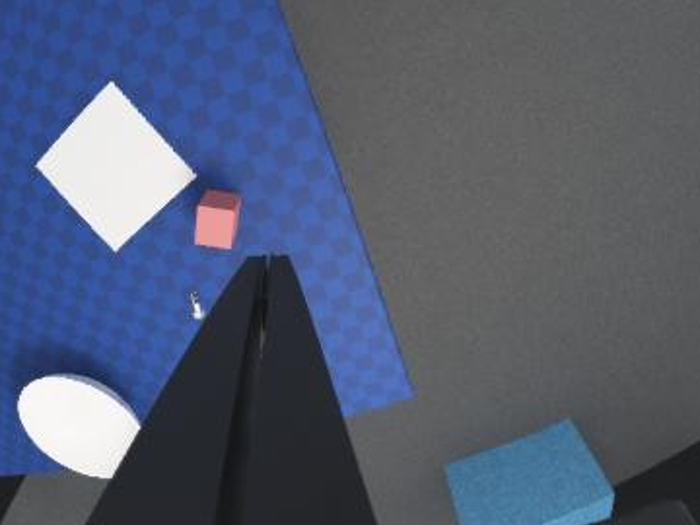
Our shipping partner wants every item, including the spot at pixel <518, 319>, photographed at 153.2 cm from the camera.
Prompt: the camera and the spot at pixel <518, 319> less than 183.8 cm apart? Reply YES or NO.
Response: YES.

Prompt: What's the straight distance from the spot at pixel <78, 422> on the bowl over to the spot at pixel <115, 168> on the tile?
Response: Roughly 31.5 cm in a straight line.

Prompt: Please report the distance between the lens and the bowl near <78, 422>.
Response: I'd say 49 cm.

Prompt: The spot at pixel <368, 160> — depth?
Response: That's 107.7 cm.

